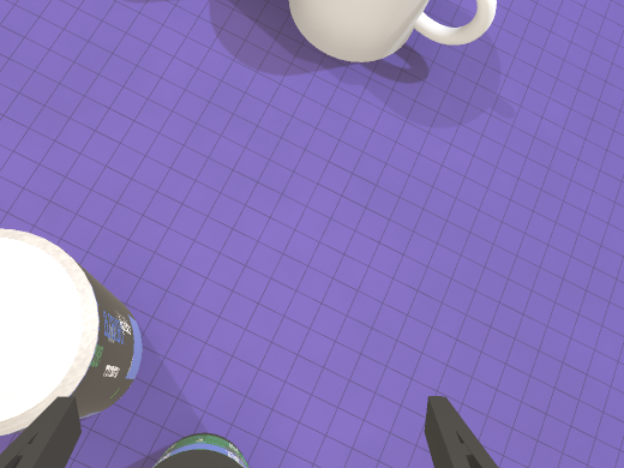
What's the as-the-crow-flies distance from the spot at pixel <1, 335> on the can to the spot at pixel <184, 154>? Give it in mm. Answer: 172 mm
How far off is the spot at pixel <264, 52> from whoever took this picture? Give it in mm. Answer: 354 mm
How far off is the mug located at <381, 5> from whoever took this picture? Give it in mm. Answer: 310 mm
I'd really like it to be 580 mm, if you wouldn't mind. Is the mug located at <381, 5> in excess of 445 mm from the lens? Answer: No
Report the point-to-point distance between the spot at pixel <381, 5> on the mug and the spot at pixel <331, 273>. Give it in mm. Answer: 146 mm
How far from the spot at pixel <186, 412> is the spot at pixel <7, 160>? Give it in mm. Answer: 167 mm
